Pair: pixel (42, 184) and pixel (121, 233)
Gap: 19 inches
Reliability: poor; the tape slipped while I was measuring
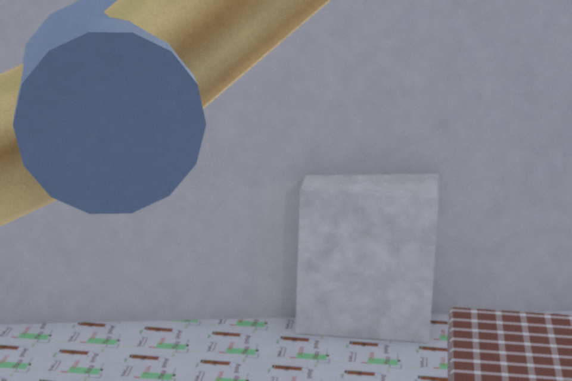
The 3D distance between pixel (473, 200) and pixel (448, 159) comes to 5 inches.
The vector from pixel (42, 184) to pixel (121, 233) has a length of 118 inches.
